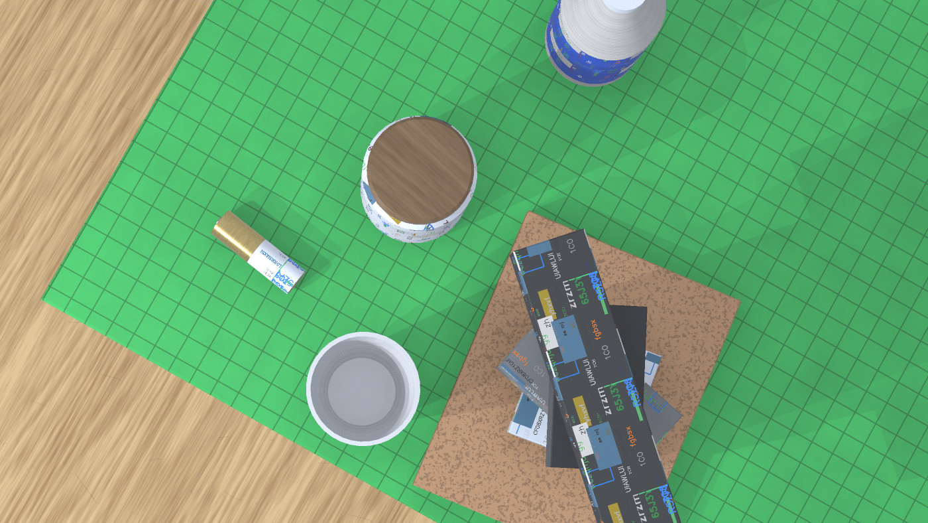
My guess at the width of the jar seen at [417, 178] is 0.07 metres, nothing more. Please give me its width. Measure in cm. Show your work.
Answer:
Distance from the camera ≈ 169.8 cm
Opposite edges: (361, 170), (475, 189)
Apparent size = sqrt((475 - 361)^2 + (189 - 170)^2) = 116 px
Focal length ≈ 2550 px
Actual size = distance from the camera * apparent size / focal length = 169.8 * 116 / 2550 = 7.7 cm
